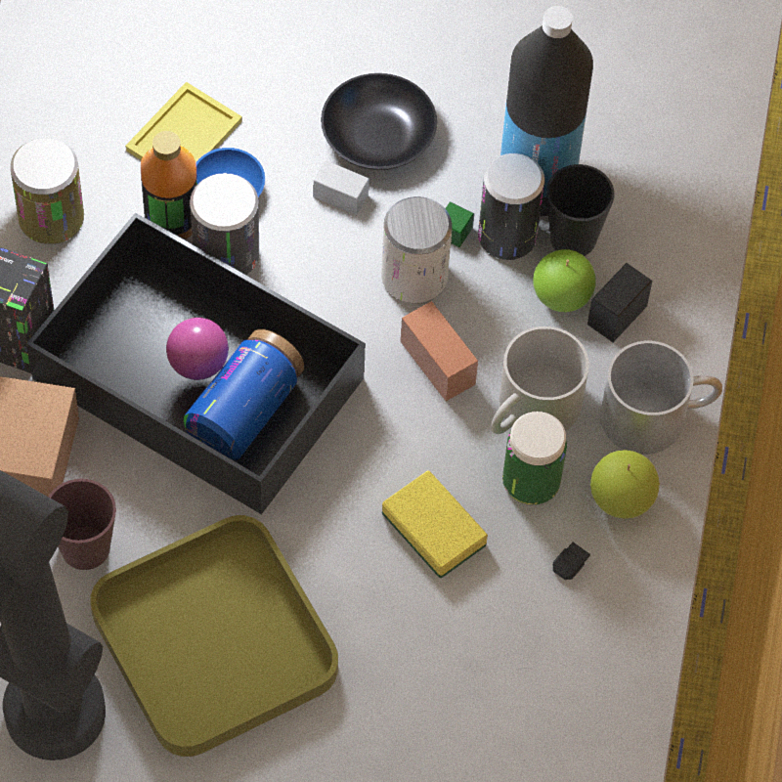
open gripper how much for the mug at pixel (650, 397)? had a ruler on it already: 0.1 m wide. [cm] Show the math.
Real span ≈ 10.0 cm (given)
So the width is 10.0 cm.
